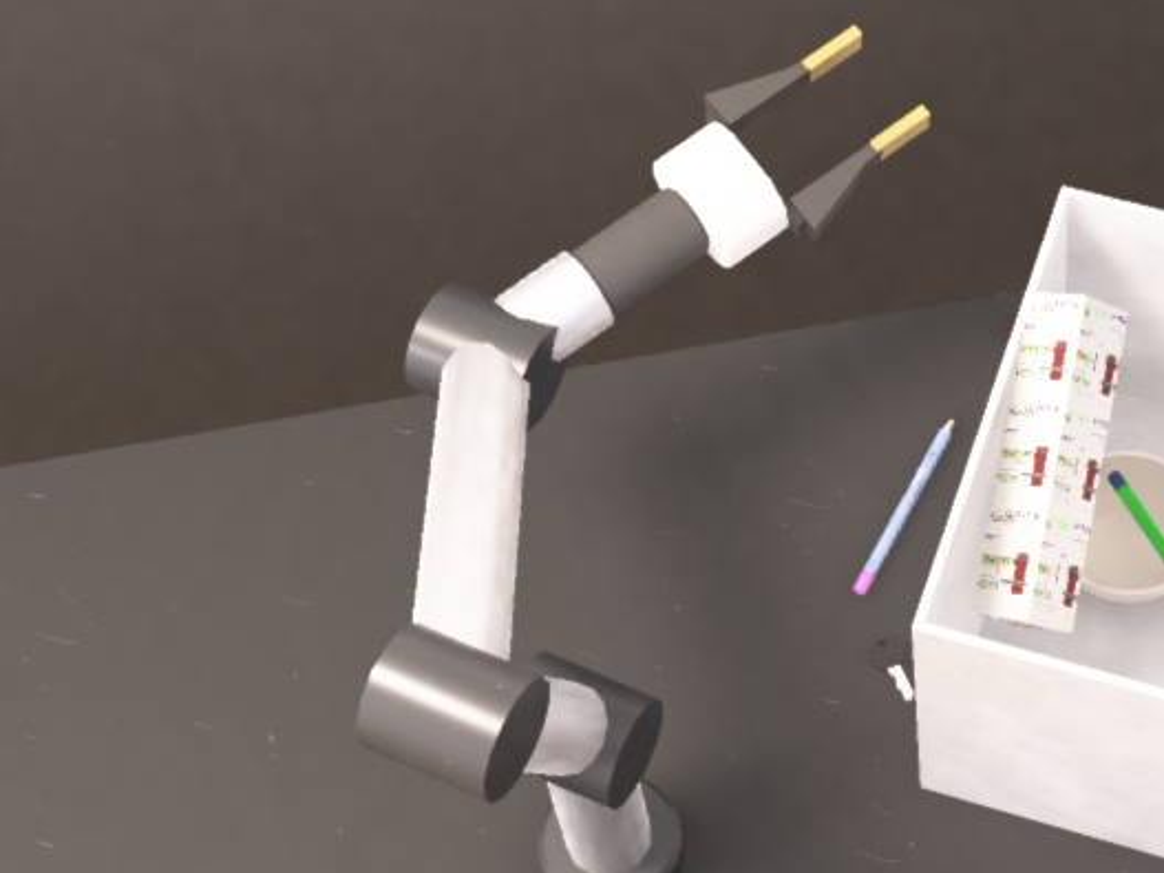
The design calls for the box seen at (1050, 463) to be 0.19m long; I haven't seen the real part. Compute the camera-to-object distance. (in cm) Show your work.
Actual size ≈ 18.8 cm
Endpoints: (1021, 623), (1080, 297)
Size in the image = √((1080 − 1021)² + (623 − 297)²) = 331 px
Focal length ≈ 3070 px
Distance = focal length × actual size / size in the image = 3070 × 18.8 / 331 = 174.4 cm
